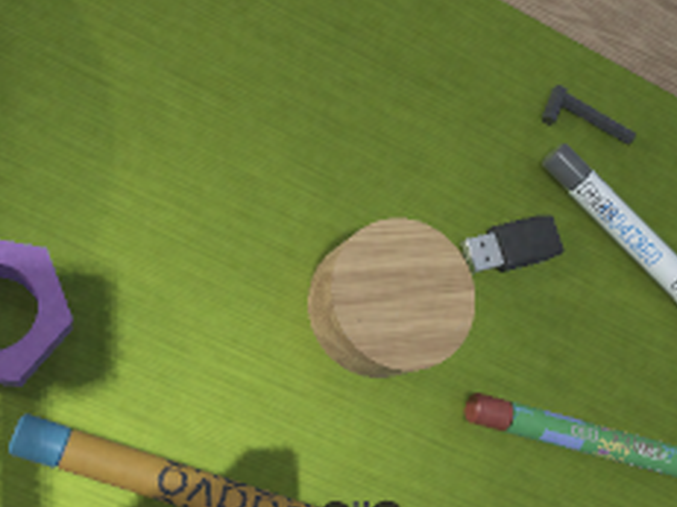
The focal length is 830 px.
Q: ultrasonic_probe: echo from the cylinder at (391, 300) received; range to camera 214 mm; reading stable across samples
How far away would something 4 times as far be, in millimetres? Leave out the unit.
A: 856
